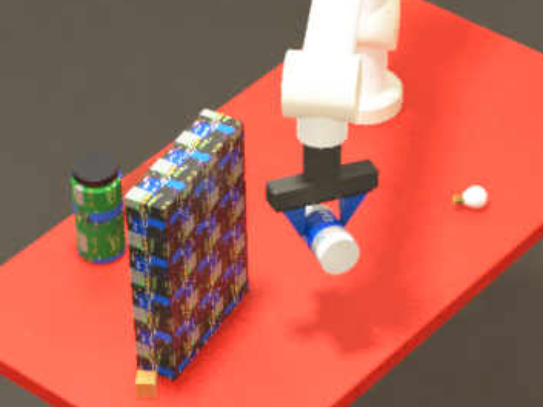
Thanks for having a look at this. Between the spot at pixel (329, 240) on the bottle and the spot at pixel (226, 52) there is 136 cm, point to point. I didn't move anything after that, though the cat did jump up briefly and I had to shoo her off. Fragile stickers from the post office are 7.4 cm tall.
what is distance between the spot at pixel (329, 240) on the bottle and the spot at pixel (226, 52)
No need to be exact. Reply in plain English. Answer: Going straight from the spot at pixel (329, 240) on the bottle to the spot at pixel (226, 52) covers 136 cm.
